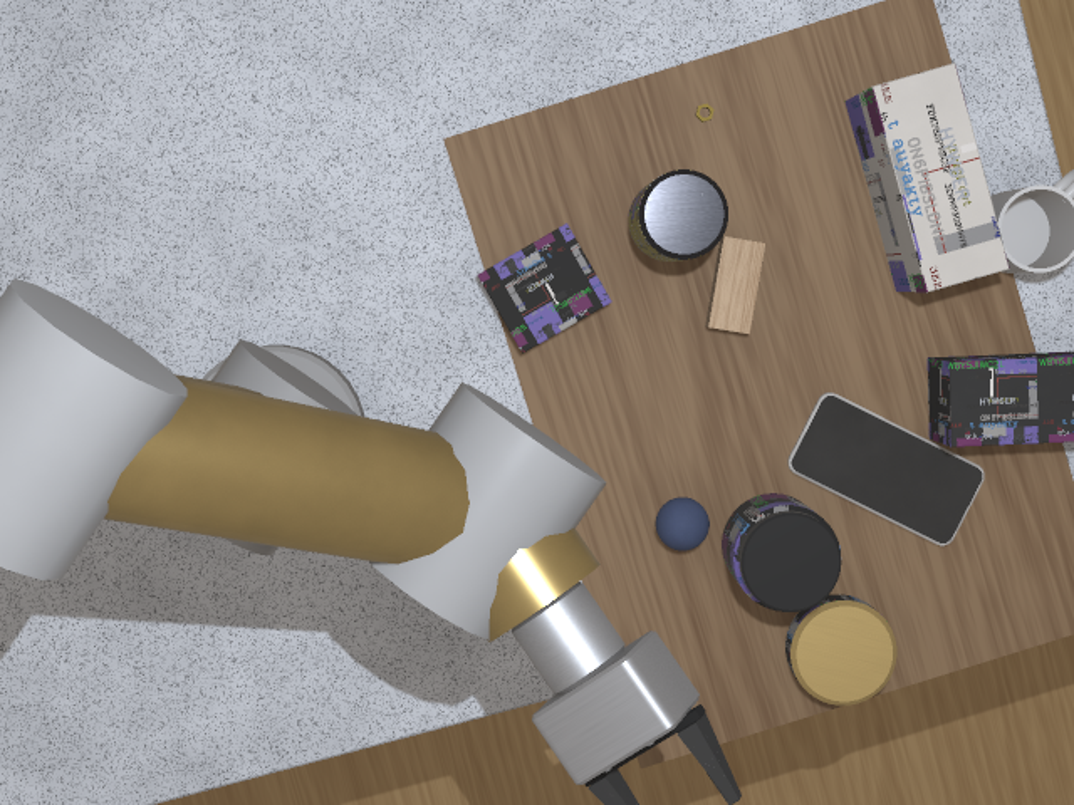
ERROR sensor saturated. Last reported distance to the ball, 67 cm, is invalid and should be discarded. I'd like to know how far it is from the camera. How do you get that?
True span ≈ 4.1 cm
Endpoints: (656, 523), (709, 523)
Span in pixels = 709 - 656 = 53 px
Focal length ≈ 1740 px
Depth = focal length * true span / span in pixels = 1740 * 4.1 / 53 = 134.6 cm
